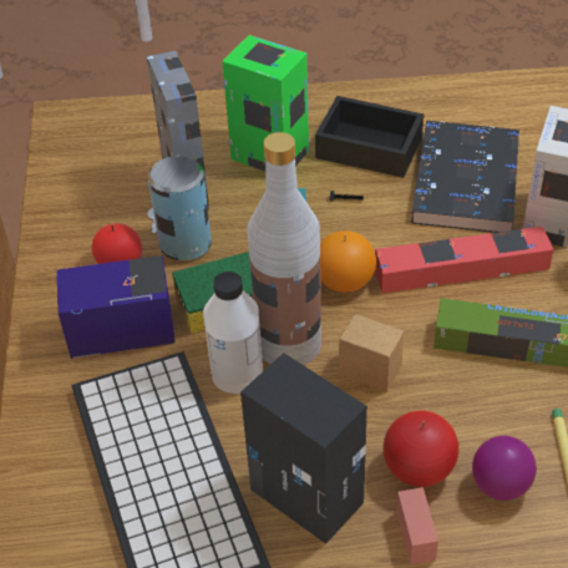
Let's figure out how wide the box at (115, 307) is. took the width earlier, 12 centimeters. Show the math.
Physical size = 12.0 cm (from the question)
There's nothing to calculate: the width is 12.0 cm.
